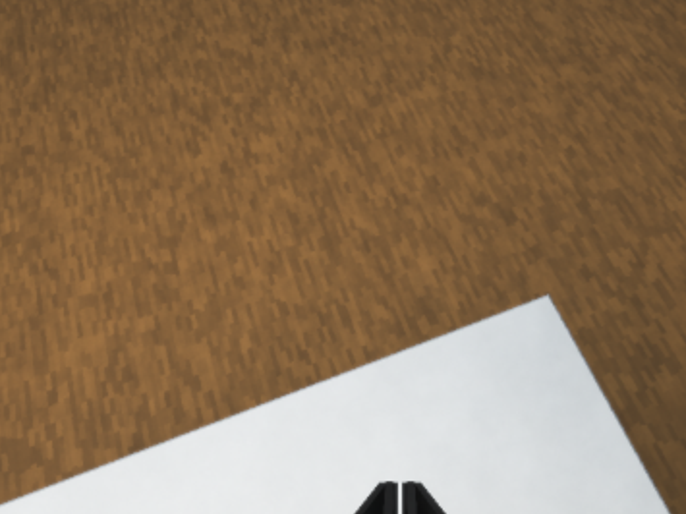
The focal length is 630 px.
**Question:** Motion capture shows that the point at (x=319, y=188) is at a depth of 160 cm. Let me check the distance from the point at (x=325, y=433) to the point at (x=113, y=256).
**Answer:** 122.5 cm

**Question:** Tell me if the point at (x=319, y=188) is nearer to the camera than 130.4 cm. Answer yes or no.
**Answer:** no

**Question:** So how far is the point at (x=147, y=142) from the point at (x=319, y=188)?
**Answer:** 49.9 cm

